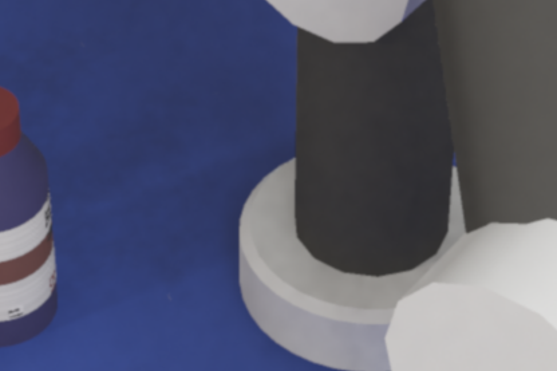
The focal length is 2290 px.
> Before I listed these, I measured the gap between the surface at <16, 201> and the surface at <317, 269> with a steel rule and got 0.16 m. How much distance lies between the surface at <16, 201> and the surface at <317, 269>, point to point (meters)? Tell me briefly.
It's 0.16 m.
